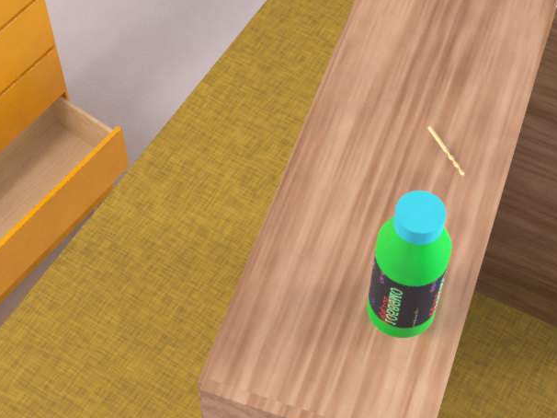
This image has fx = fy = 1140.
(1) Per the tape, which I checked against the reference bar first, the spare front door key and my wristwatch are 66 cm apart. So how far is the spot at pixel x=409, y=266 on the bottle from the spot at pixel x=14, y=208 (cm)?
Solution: 169.9 cm.
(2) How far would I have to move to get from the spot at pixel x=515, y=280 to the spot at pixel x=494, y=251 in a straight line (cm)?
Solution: 5.4 cm.
